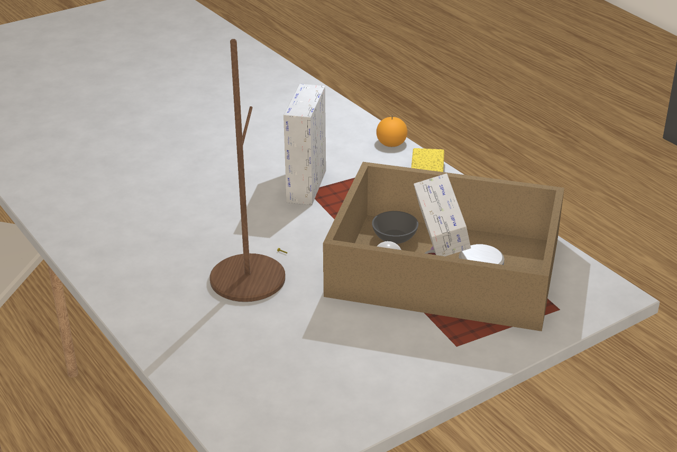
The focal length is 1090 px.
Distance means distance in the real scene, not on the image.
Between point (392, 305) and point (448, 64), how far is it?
I'd say 2.84 m.
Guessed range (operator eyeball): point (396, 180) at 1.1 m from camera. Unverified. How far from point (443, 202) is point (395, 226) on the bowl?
0.21 m
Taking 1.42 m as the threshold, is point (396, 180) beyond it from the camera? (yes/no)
yes
